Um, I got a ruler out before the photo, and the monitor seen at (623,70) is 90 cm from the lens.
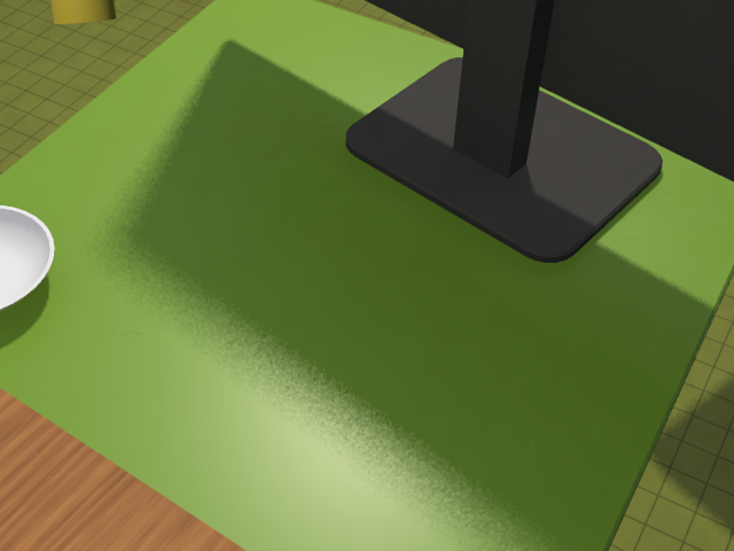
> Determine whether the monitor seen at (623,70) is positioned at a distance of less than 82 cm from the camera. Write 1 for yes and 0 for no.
0
